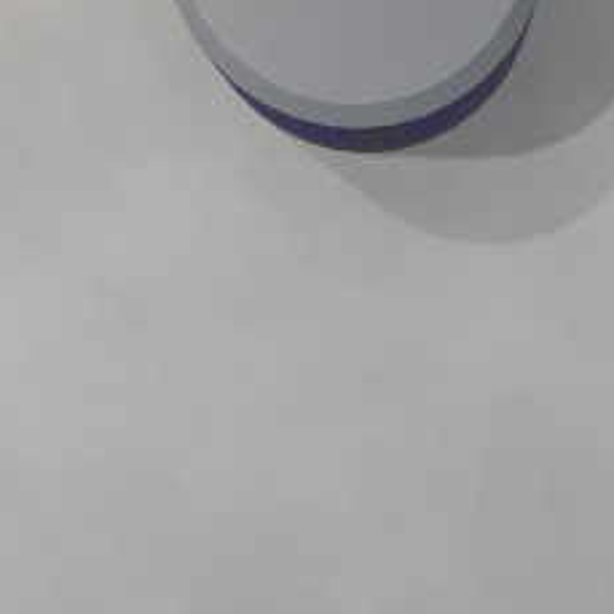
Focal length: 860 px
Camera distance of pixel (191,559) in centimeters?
23 cm or so.
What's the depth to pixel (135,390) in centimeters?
The camera is 23 cm from pixel (135,390).
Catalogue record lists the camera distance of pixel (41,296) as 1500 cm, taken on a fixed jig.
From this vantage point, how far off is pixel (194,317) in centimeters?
The depth is 23 cm.
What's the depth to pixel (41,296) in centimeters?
1500 cm can't be right. It looks like about 24 cm.
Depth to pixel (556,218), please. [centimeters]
Maybe 22 cm.
